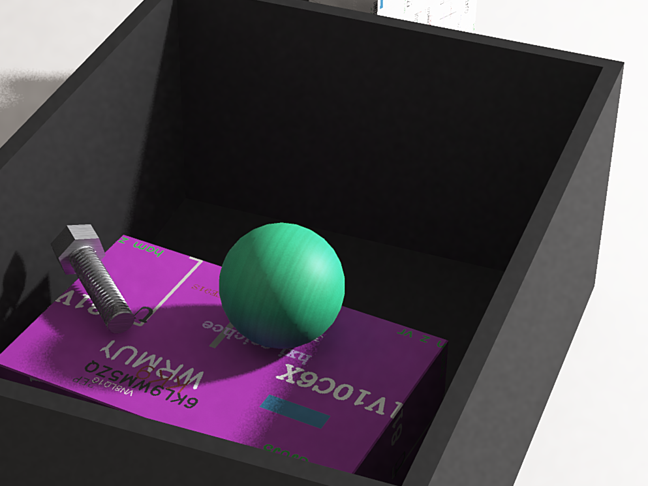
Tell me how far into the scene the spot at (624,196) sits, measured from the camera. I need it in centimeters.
Roughly 121.1 centimeters.
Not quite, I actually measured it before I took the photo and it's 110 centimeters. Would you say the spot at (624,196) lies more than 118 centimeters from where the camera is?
No.
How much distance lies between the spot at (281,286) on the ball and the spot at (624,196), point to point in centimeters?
Roughly 37.5 centimeters.
